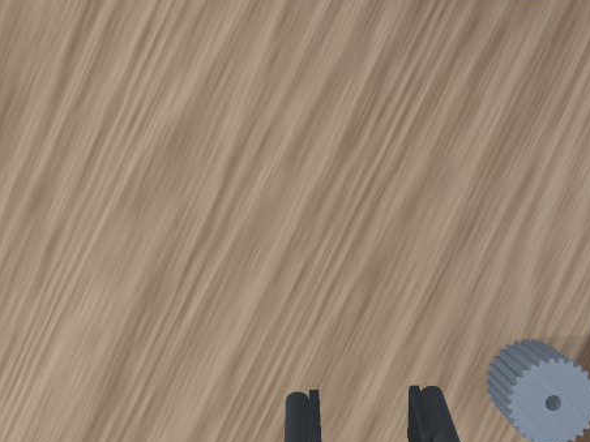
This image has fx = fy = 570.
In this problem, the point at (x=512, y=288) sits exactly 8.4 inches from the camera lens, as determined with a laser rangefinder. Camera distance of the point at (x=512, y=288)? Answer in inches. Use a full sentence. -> The z-distance from the camera to the point at (x=512, y=288) is 8.4 inches.
